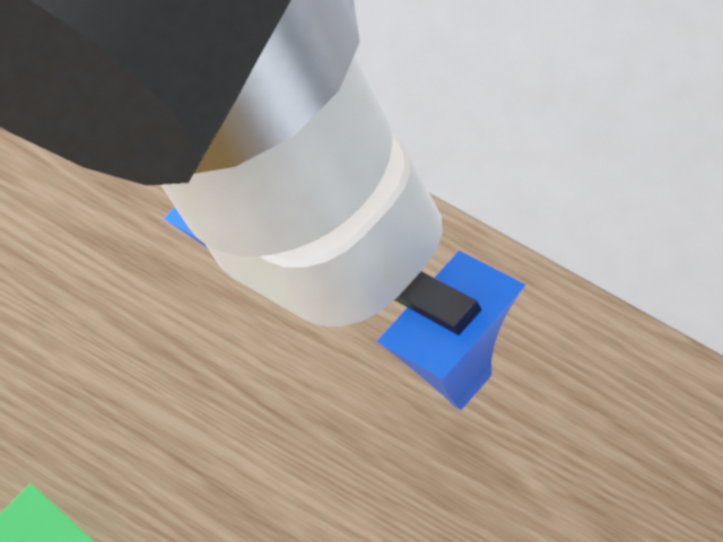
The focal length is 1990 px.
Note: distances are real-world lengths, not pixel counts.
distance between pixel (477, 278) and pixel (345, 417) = 35.1 centimetres.
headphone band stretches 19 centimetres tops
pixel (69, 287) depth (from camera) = 98.5 centimetres.
